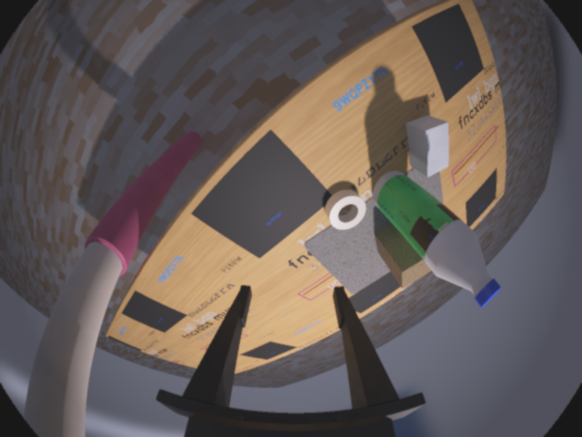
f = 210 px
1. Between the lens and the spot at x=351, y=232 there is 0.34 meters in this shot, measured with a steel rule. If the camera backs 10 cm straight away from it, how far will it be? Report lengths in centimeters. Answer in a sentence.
That would be 44 cm.
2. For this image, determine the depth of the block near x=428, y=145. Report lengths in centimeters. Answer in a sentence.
The camera is 22.1 cm from the block near x=428, y=145.
